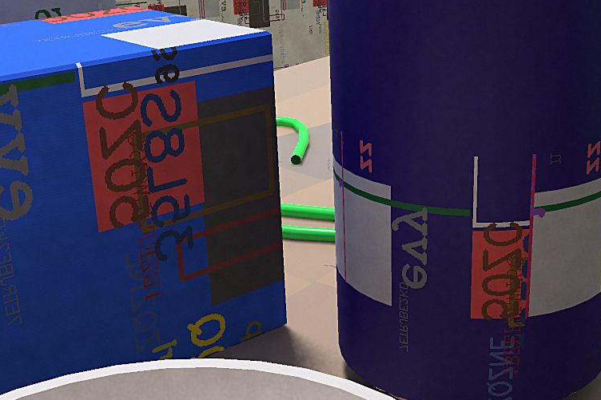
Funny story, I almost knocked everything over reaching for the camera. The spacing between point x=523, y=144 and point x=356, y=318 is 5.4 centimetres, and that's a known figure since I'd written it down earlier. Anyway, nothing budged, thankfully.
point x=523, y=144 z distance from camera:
16.9 centimetres
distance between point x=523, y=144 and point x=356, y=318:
5.4 centimetres
